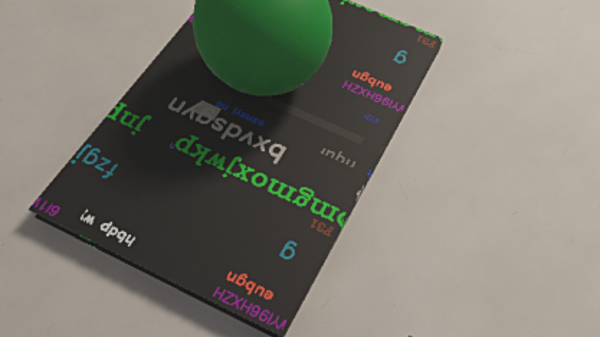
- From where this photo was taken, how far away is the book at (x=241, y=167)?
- roughly 0.336 m
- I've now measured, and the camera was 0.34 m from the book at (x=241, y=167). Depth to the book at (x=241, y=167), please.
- 0.34 m
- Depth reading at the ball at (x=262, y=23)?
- roughly 0.306 m
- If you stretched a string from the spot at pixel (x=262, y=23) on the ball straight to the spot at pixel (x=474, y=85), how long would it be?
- roughly 0.149 m
